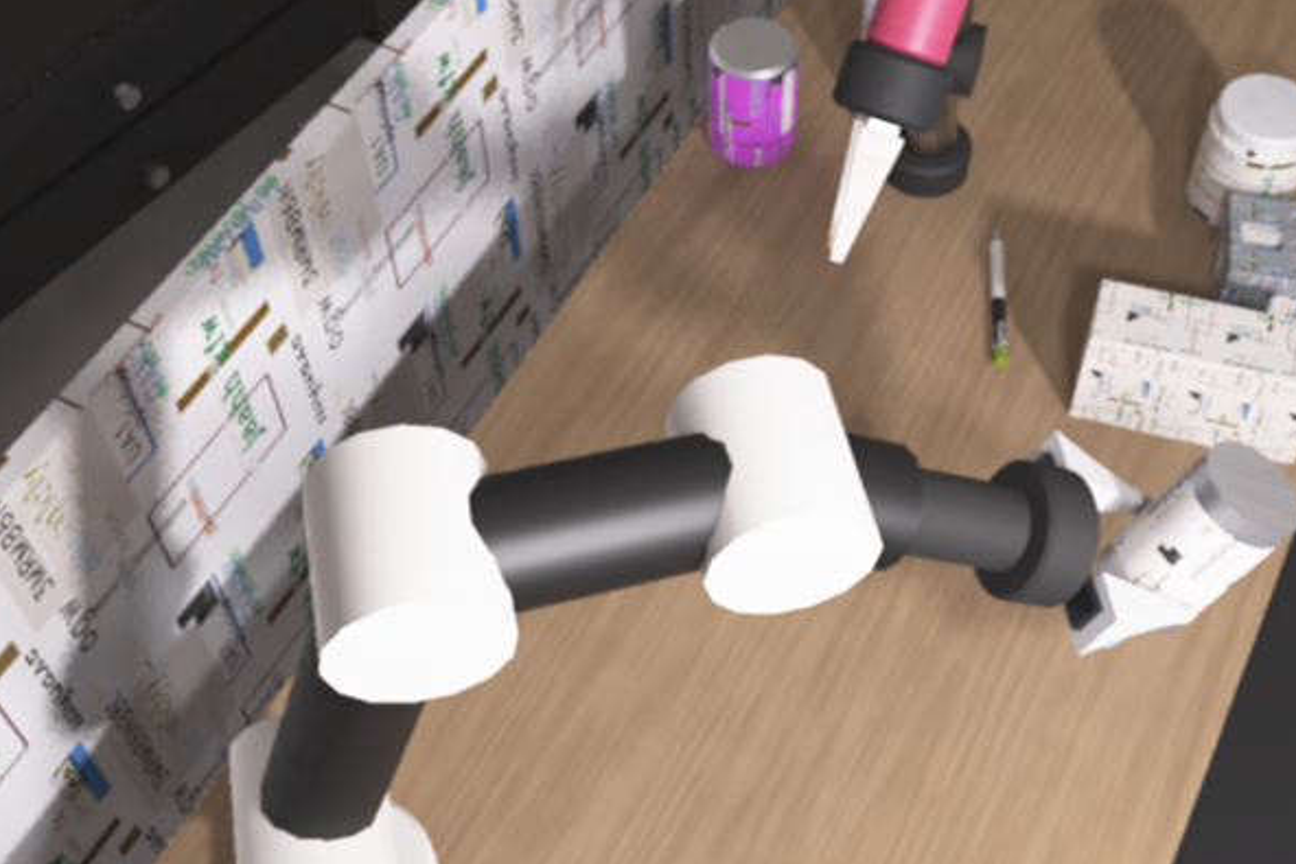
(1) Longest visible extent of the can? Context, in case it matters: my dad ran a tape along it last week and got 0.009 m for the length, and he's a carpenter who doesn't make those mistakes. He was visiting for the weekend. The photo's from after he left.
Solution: Roughly 0.12 m. The 0.009 m figure must have the wrong number or unit.
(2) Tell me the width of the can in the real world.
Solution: ~0.07 m
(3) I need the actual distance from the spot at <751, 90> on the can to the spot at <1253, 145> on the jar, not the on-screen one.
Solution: ~0.4 m
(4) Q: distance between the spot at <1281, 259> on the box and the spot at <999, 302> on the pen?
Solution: ~0.22 m
